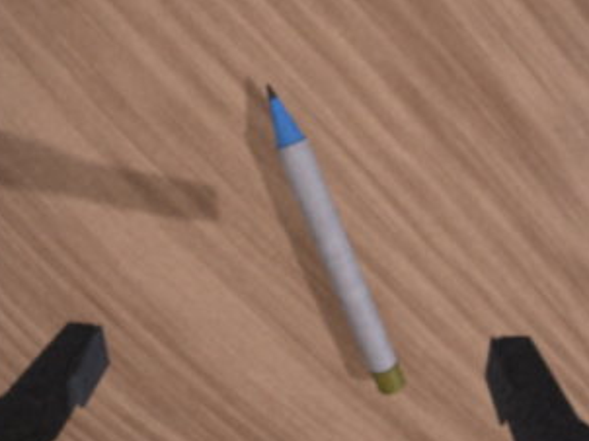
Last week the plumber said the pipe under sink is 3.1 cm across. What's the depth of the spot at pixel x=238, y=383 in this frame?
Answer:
Roughly 19 cm
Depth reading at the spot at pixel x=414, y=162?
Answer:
Roughly 16 cm
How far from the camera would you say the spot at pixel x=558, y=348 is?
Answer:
Roughly 17 cm
